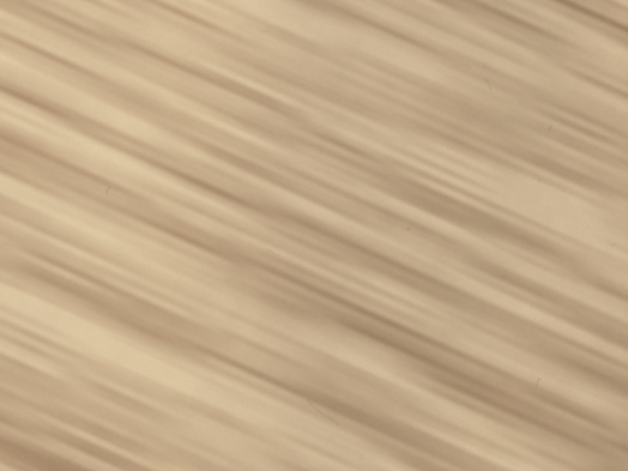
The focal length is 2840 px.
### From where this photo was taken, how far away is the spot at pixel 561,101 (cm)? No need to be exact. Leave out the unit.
65

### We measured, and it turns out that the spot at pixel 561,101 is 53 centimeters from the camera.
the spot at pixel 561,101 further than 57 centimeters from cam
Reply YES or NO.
NO

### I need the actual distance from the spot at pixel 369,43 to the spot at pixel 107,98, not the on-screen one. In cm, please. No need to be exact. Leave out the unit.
5

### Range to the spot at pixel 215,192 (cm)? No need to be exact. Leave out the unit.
53

